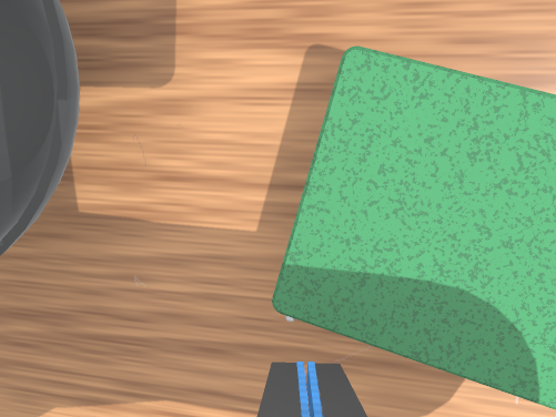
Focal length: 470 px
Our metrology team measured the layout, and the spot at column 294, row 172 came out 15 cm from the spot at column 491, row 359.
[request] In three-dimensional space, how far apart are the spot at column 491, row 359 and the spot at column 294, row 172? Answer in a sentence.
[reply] Taking depth into account, the spot at column 491, row 359 and the spot at column 294, row 172 are 15 cm apart.
